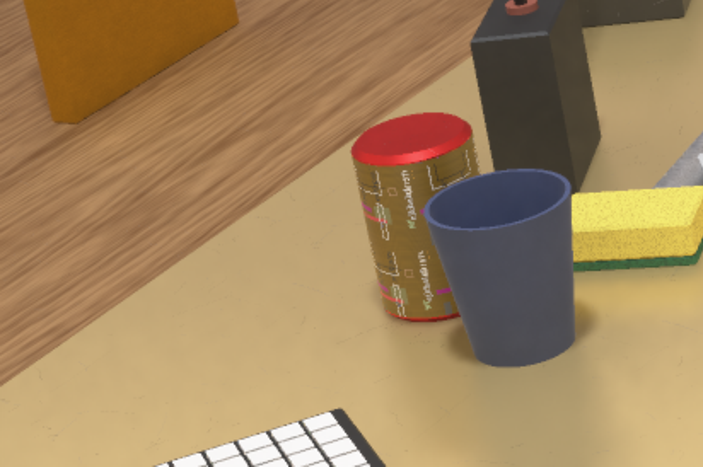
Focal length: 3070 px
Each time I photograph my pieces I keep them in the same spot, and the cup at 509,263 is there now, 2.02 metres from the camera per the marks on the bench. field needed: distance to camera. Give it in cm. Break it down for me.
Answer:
Depth ≈ 202.0 cm (given)
Answer: 202.0 cm
